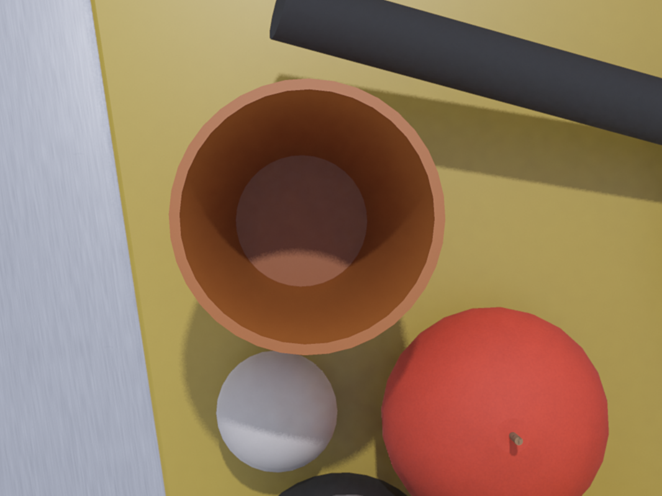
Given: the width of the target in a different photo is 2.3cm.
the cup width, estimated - 7.7cm.
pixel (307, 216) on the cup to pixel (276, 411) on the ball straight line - 7.8cm.
